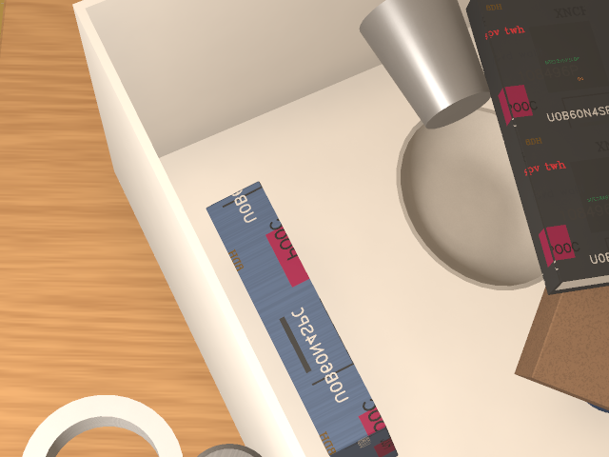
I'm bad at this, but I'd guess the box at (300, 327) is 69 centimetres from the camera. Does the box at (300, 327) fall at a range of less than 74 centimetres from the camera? nope
